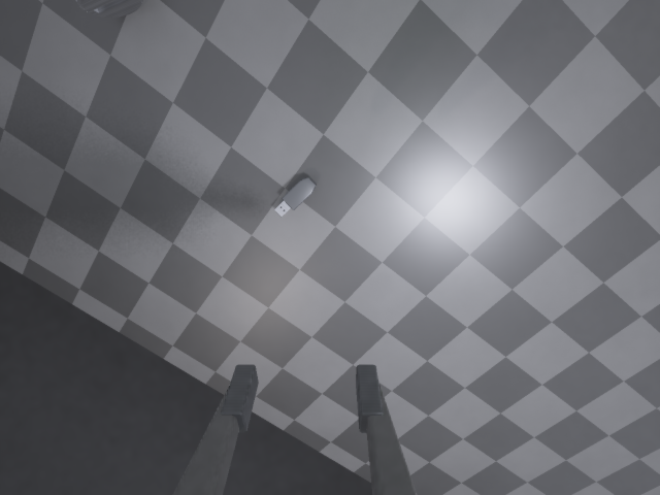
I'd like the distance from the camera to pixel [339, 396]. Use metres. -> ~0.326 metres.
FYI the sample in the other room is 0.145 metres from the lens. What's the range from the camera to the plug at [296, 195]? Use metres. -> ~0.237 metres.
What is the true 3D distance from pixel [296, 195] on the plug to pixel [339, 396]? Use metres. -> ~0.222 metres.
